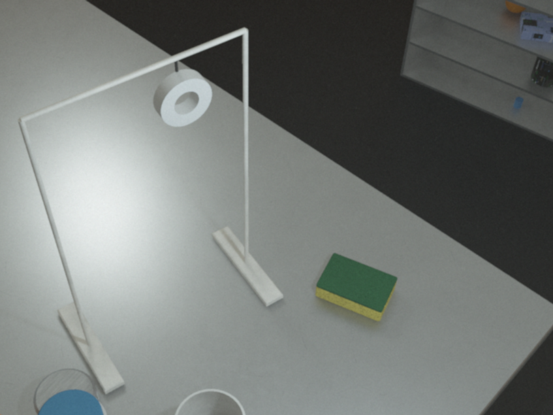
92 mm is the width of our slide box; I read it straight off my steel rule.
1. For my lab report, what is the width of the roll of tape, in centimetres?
The roll of tape: about 6.3 centimeters.
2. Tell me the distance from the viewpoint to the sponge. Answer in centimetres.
121.1 centimeters from the camera.
